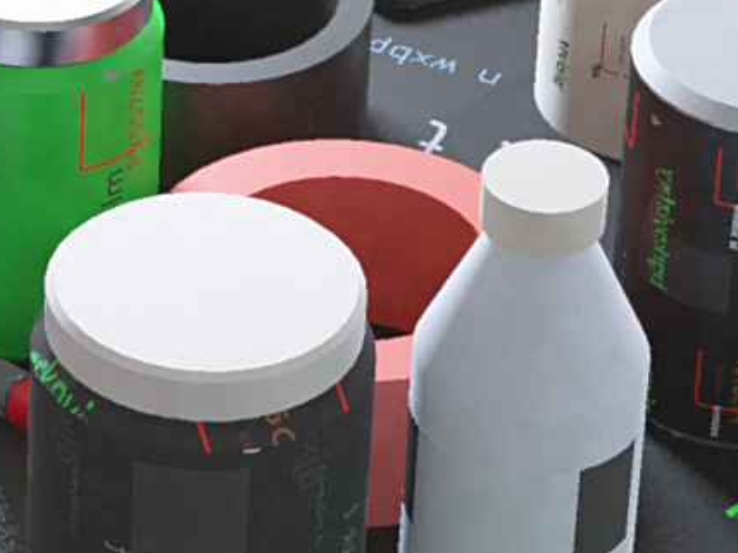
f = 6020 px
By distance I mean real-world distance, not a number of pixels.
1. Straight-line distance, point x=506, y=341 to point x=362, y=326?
0.1 feet.
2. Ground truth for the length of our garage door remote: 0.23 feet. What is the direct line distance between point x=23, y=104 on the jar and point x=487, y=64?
0.7 feet.
